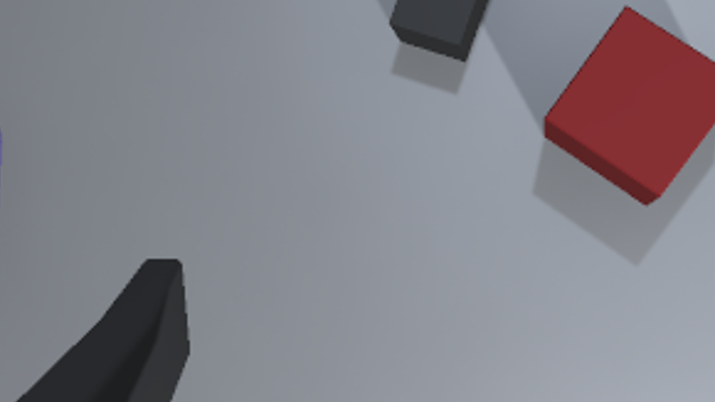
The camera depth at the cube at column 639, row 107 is 342 mm.
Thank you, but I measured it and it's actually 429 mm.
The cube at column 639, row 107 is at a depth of 429 mm.
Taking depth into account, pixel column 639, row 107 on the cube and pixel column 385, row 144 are 143 mm apart.
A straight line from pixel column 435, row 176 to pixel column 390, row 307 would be 75 mm long.
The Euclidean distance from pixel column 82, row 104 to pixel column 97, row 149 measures 28 mm.
